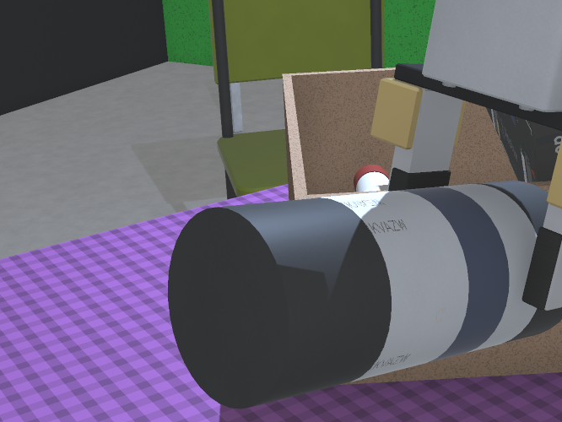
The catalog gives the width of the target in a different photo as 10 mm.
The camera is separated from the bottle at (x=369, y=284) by 288 mm.
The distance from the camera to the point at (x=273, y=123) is 4190 mm.
